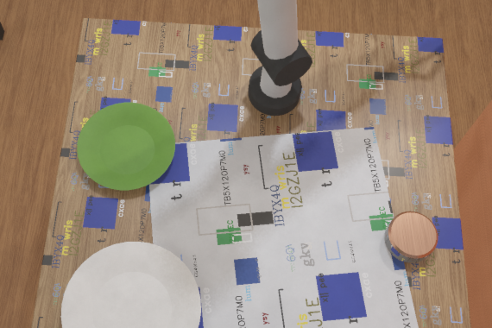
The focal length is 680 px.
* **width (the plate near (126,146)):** 17.7cm
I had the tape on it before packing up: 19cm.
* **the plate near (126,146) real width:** 19cm
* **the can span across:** 9cm
